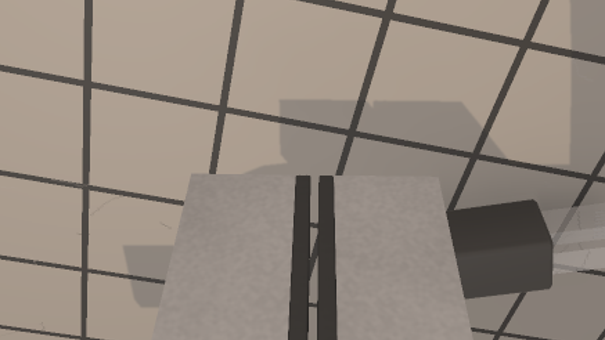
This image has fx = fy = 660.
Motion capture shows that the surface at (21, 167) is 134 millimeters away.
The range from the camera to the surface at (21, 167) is 134 millimeters.
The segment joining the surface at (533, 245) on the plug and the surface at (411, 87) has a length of 38 millimeters.
